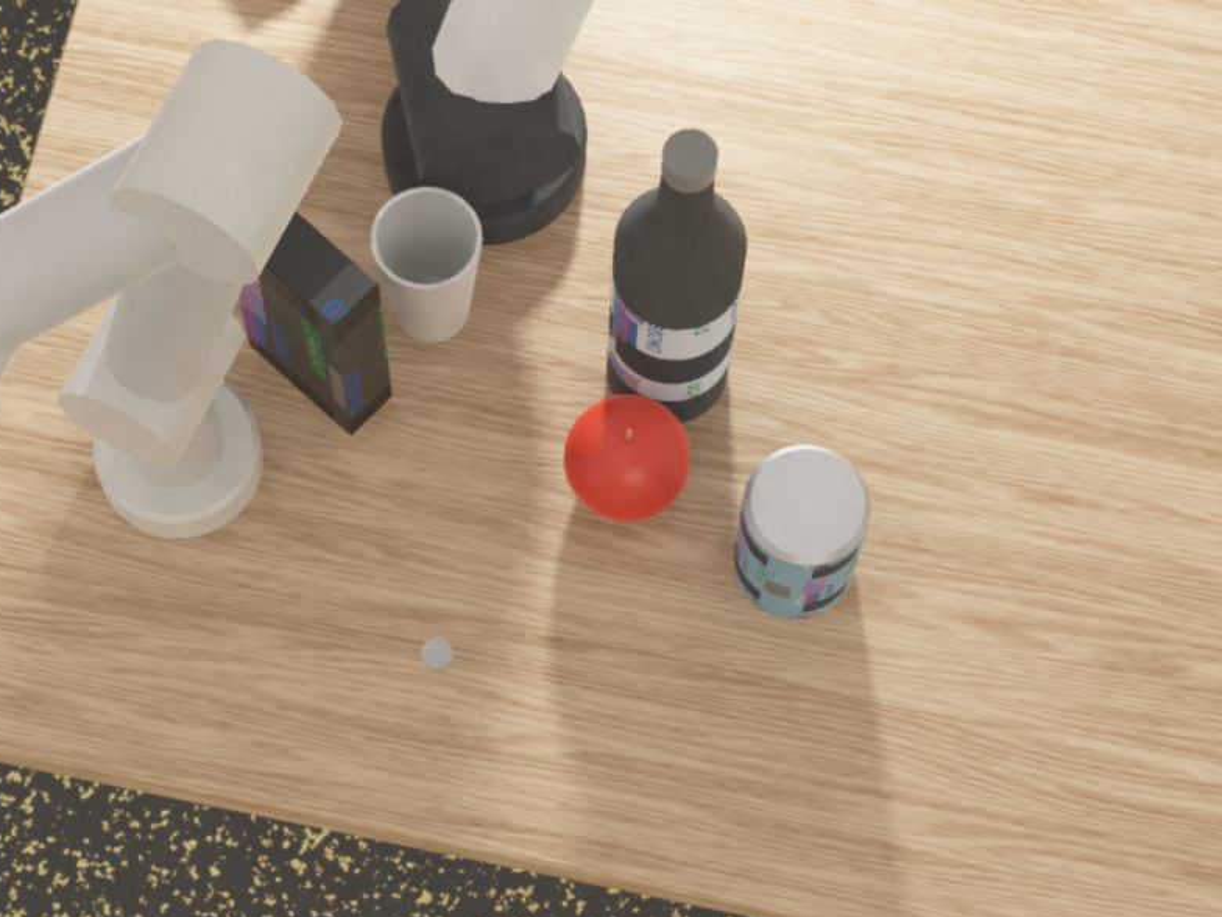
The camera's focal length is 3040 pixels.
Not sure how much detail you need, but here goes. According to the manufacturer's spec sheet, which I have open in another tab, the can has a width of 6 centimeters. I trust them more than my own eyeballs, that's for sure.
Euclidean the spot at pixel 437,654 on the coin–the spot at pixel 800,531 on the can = 20 centimeters
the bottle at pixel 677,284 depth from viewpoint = 143 centimeters
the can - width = 6 centimeters
